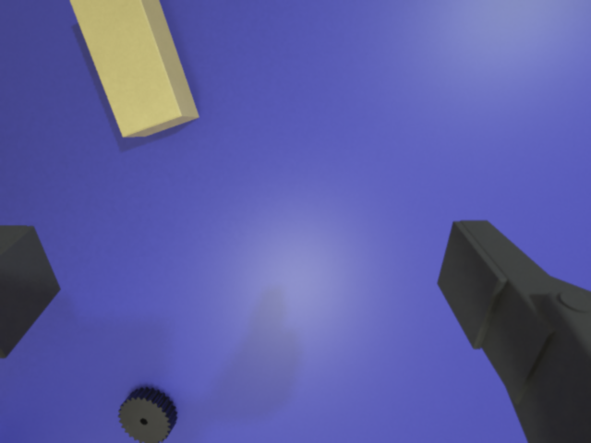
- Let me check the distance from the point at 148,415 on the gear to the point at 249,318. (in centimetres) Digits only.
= 12.1
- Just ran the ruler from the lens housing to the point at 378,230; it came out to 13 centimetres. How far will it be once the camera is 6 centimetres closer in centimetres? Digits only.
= 7
